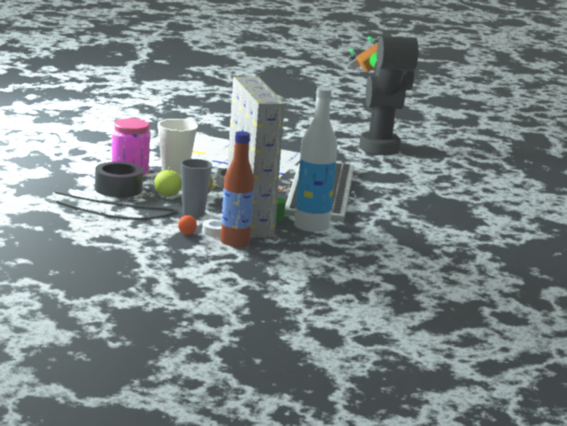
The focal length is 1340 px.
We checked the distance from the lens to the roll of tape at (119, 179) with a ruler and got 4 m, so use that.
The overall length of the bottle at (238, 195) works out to 0.3 m.
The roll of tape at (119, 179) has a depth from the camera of 4 m.
